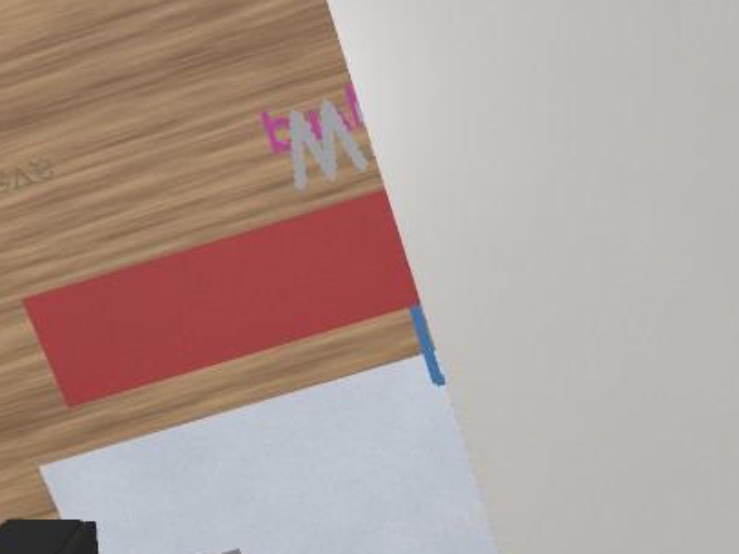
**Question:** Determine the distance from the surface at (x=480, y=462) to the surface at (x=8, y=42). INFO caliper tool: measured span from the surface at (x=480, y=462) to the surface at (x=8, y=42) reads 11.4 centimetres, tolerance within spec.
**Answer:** 11.4 centimetres

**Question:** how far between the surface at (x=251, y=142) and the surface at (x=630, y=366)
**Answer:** ~8.2 centimetres

